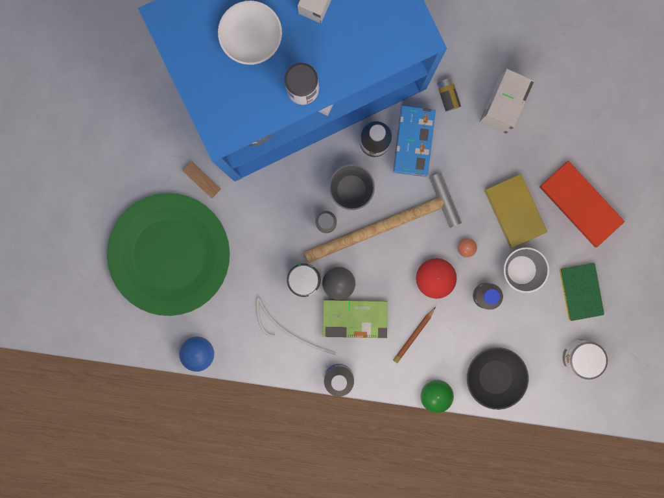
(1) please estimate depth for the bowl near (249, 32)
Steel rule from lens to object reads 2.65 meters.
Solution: 2.65 meters
